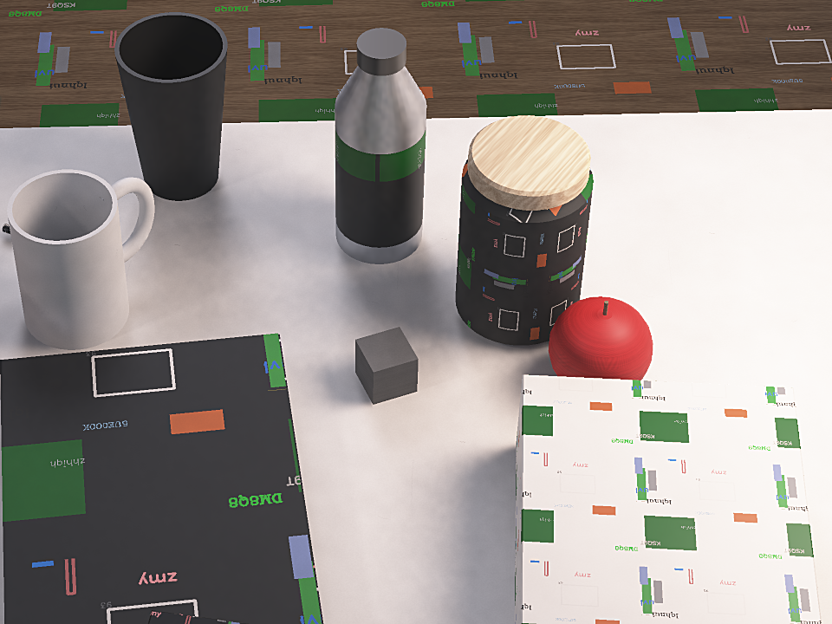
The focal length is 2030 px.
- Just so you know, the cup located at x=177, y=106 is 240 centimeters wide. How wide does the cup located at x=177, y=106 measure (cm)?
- That 240 centimeters doesn't fit this picture. I'd estimate 6.2 centimeters.
